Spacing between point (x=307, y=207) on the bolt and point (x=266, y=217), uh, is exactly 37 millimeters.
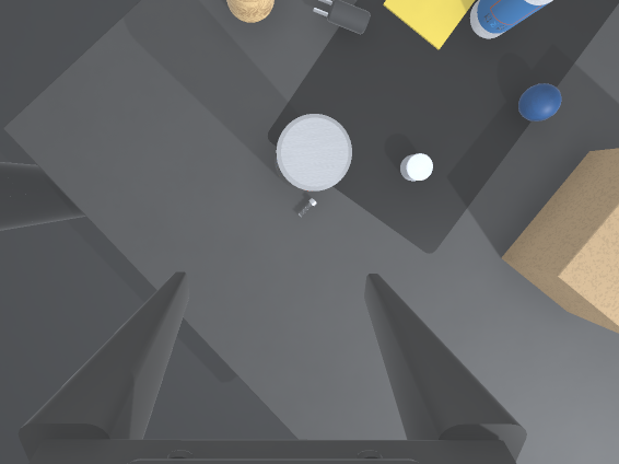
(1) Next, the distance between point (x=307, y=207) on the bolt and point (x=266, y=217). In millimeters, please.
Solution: 37 millimeters
